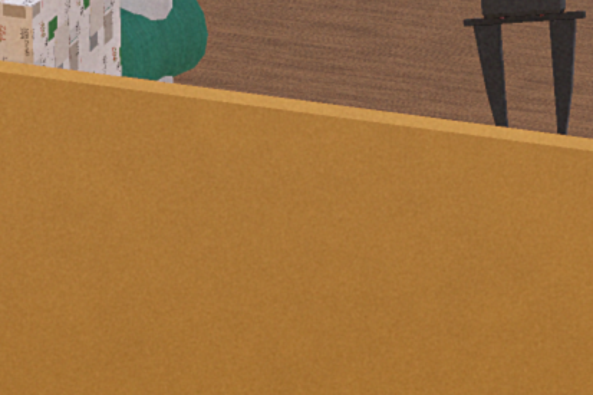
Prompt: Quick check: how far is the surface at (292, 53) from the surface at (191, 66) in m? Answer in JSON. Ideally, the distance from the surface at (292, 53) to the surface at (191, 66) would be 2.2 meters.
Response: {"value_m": 2.45}

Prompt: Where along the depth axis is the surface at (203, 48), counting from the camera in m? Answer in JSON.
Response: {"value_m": 3.64}

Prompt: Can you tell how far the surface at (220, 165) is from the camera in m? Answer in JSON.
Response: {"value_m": 2.71}

